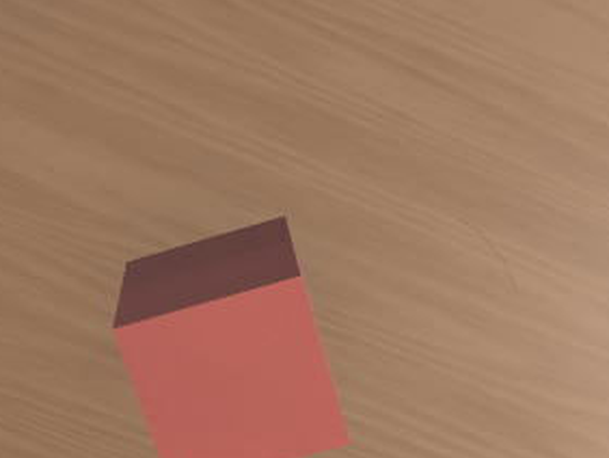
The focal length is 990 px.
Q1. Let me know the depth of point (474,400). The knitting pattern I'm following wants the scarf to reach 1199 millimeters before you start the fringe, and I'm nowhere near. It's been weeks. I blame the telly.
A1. It's roughly 267 millimeters from the lens.

